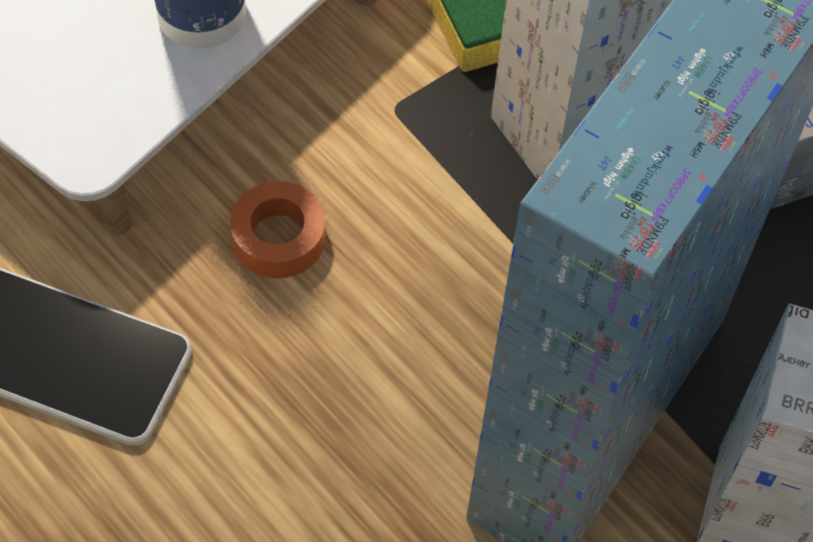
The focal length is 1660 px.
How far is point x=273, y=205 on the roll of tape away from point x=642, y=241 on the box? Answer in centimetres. I'd say 40.4 cm.
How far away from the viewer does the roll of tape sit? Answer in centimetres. That's 99 cm.
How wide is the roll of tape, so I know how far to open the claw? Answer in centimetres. Approximately 5.5 cm.
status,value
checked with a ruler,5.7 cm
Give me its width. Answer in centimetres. 5.7 cm wide.
